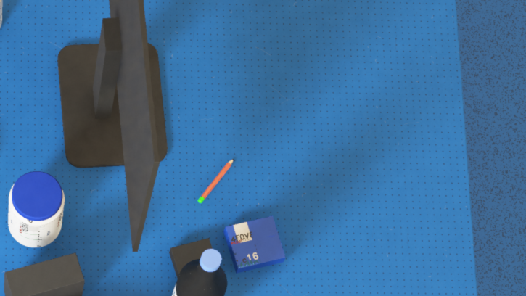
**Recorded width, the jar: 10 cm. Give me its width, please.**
The stated value is 10 cm.

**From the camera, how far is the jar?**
That's 349 cm.

